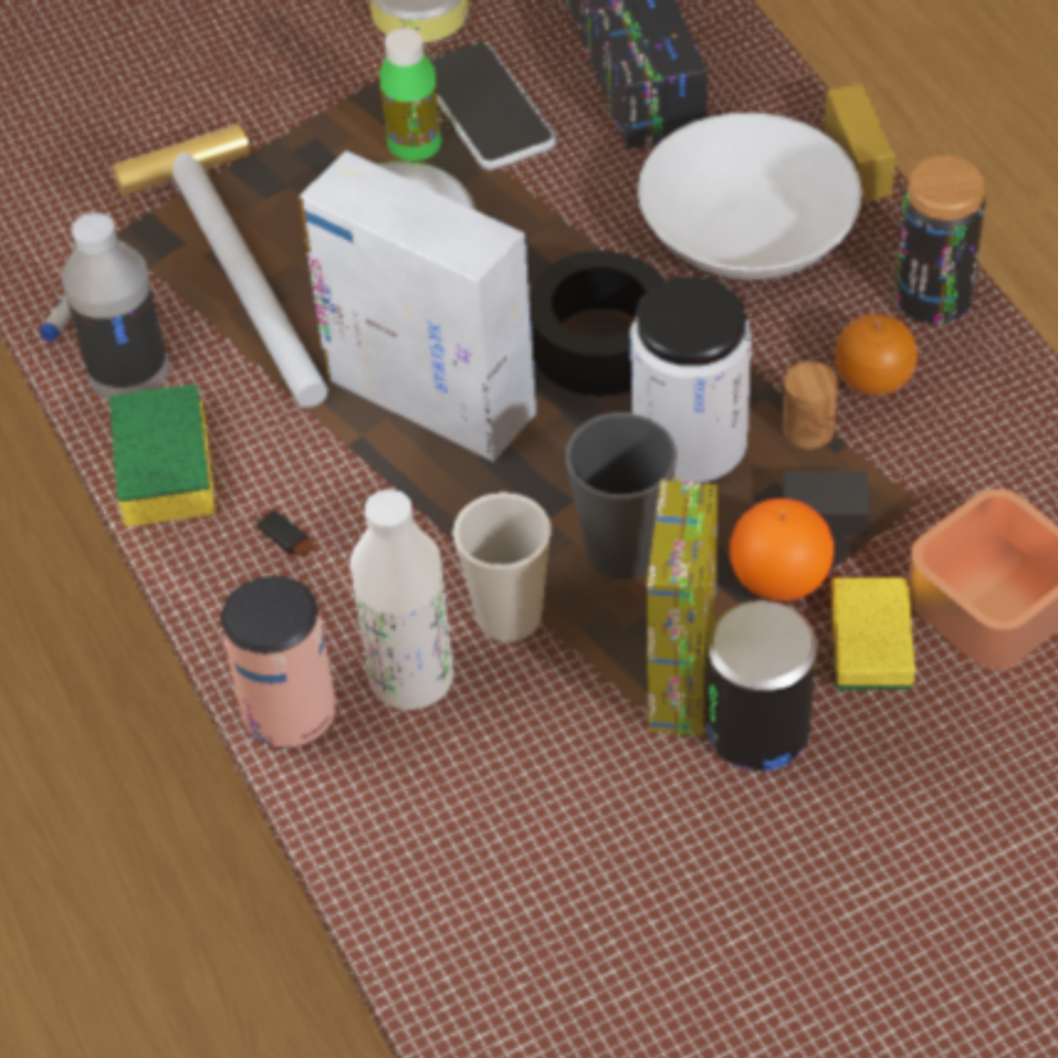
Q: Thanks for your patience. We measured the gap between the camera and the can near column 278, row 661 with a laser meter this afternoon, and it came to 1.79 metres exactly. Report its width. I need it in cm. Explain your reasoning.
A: Depth = 179.0 cm (as stated)
Opposite edges: (233, 670), (325, 652)
Span in pixels = √((325 - 233)² + (670 - 652)²) = 94 px
Focal length ≈ 2620 px
Physical span = depth × span in pixels / focal length = 179.0 × 94 / 2620 = 6.4 cm
